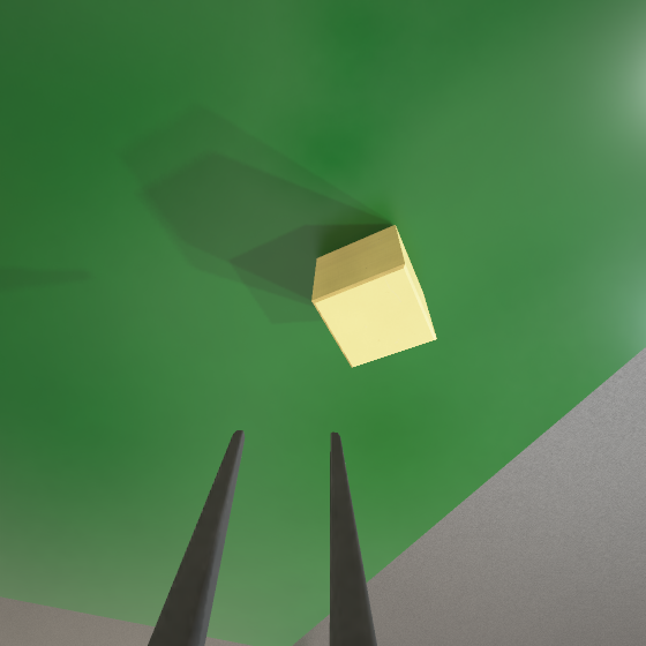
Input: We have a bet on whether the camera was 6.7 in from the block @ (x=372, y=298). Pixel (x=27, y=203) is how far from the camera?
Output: About 7.4 in.
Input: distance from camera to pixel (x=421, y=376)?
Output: About 9.5 in.
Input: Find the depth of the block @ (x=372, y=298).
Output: About 6.4 in.
